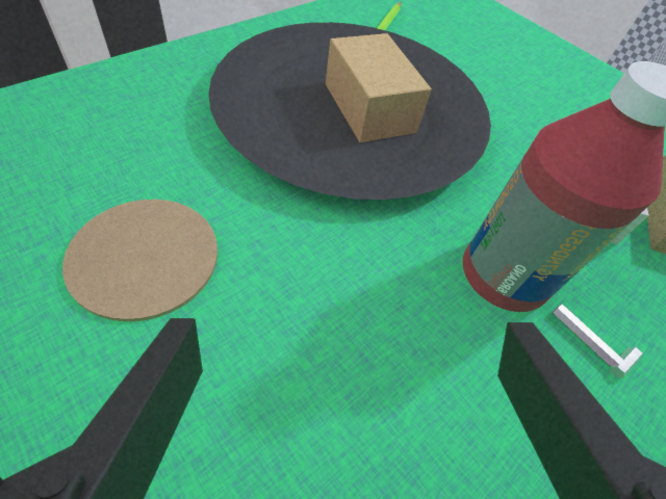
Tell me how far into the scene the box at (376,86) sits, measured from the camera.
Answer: 349 millimetres
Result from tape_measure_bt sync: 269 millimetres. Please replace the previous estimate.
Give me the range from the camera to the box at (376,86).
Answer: 269 millimetres
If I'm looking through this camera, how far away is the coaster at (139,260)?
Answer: 220 millimetres
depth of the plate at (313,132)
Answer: 292 millimetres
